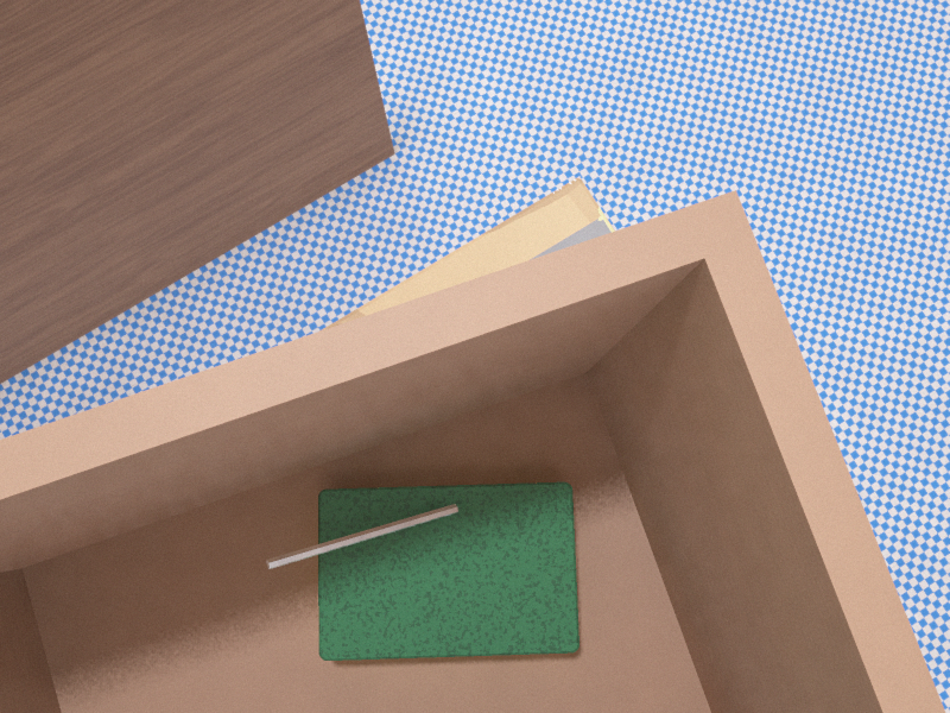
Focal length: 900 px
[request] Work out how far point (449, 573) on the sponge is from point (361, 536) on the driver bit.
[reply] About 4.4 centimeters
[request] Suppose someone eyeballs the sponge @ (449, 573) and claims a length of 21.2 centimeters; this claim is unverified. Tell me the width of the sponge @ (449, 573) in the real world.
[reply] About 7.1 centimeters
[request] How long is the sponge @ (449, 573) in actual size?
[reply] About 11 centimeters
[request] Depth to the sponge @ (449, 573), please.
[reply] About 38.6 centimeters
